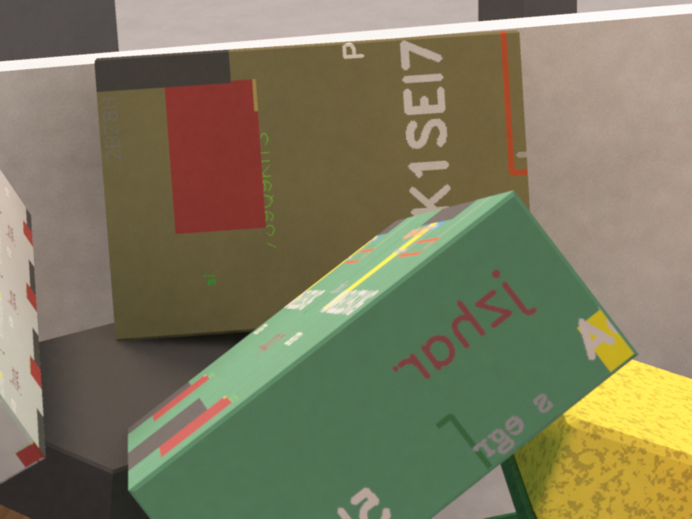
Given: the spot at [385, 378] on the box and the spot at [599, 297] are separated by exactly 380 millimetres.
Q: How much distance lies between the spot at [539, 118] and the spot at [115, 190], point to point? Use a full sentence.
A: From the spot at [539, 118] to the spot at [115, 190] it is 170 millimetres.
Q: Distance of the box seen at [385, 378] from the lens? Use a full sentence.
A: The z-distance from the camera to the box seen at [385, 378] is 403 millimetres.
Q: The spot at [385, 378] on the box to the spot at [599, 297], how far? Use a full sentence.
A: The spot at [385, 378] on the box and the spot at [599, 297] are 380 millimetres apart.
